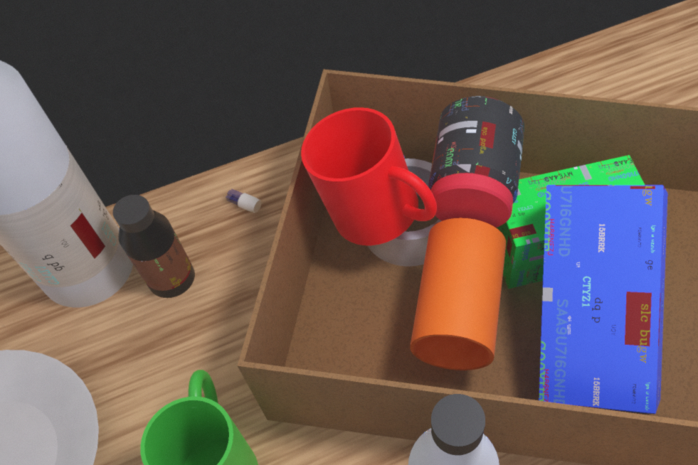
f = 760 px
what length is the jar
10.4 cm
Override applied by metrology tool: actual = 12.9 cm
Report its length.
12.9 cm
